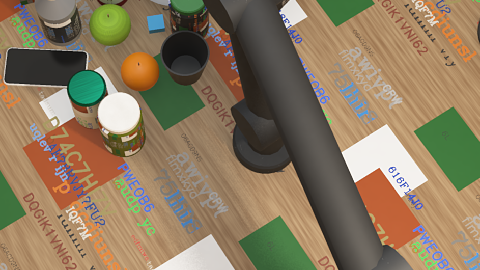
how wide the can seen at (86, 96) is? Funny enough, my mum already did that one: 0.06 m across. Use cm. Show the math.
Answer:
Real size = 6.0 cm (your figure)
Answer: 6.0 cm
